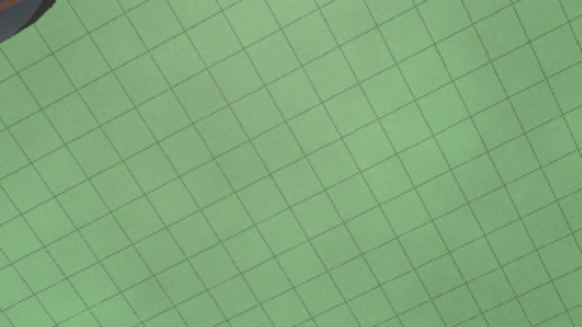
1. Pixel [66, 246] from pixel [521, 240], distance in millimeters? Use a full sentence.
The vector from pixel [66, 246] to pixel [521, 240] has a length of 104 mm.
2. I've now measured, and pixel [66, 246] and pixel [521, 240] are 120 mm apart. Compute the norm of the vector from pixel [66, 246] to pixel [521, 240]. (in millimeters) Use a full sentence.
From pixel [66, 246] to pixel [521, 240] it is 120 mm.
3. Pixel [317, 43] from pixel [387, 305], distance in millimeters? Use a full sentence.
As the crow flies, pixel [317, 43] to pixel [387, 305] is 74 mm.
